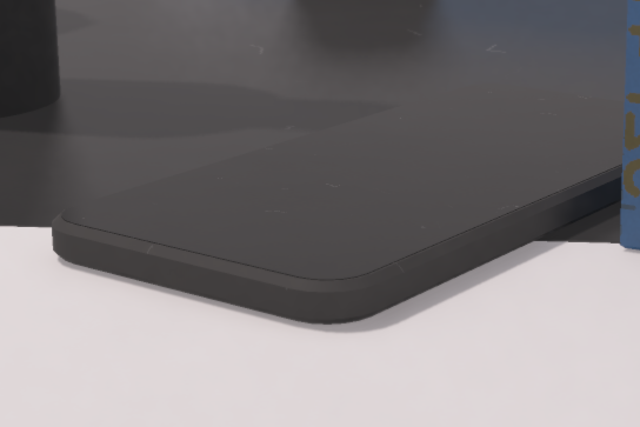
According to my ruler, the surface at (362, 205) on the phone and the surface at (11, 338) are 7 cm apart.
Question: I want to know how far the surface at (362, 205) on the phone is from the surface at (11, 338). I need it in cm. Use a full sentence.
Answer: The 3D distance between the surface at (362, 205) on the phone and the surface at (11, 338) comes to 7 cm.

